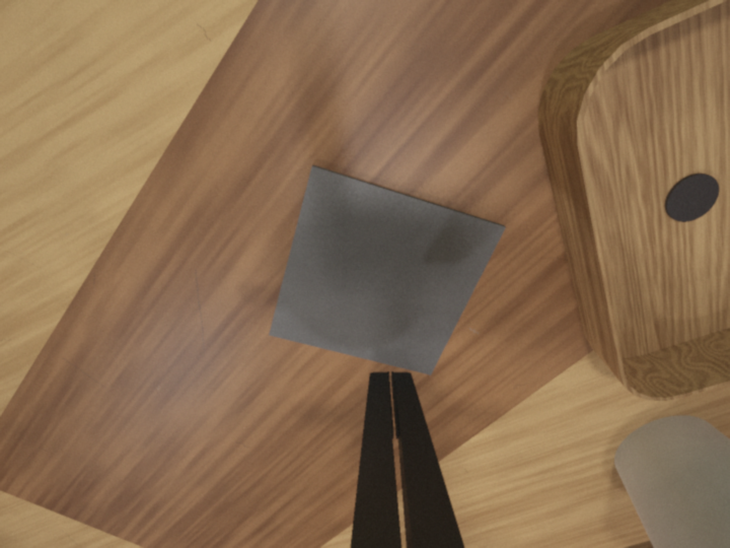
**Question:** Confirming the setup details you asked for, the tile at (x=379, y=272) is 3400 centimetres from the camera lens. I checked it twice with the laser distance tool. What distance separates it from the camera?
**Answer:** I think there's been a mix-up: it looks like 18.5 centimetres, not 3400 centimetres.

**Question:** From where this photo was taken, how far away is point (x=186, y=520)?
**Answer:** The camera is 27.3 centimetres from point (x=186, y=520).

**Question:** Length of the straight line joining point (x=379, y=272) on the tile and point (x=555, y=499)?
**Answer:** That's roughly 21.4 centimetres.

